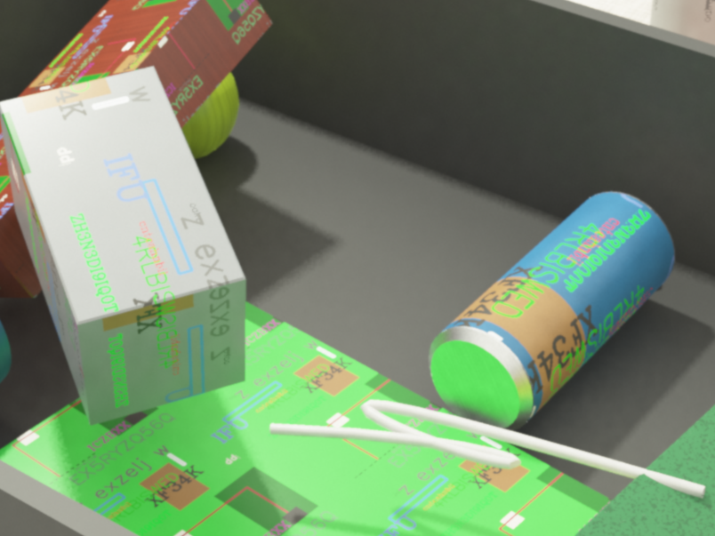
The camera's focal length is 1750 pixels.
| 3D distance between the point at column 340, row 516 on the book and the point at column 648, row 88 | 26.3 cm |
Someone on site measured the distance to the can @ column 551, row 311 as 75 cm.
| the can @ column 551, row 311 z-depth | 75 cm |
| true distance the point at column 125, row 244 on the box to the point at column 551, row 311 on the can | 19.4 cm |
